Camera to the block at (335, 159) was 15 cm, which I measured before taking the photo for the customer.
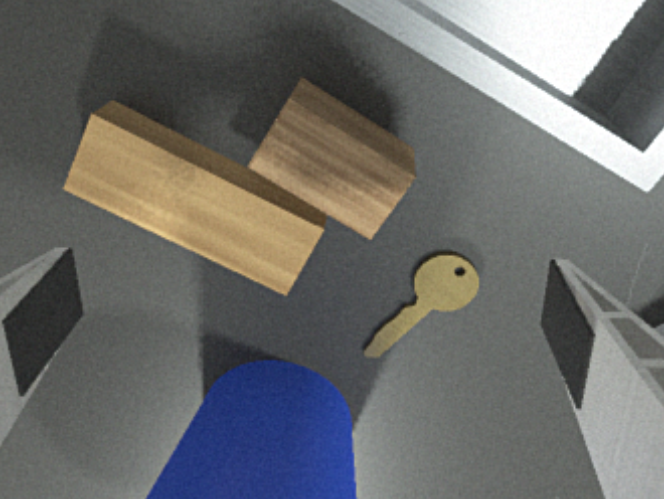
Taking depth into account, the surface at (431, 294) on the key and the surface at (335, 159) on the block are 5.8 cm apart.
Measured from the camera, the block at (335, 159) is 15 cm away.
